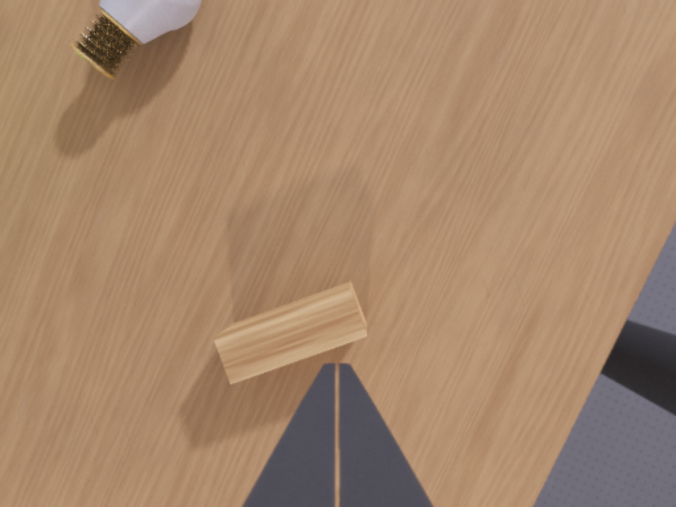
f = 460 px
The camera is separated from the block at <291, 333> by 0.232 meters.
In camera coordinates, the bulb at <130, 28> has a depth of 0.236 meters.
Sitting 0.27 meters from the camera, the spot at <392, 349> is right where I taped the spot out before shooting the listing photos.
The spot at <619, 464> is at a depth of 1.112 meters.
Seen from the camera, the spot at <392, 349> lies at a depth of 0.27 meters.
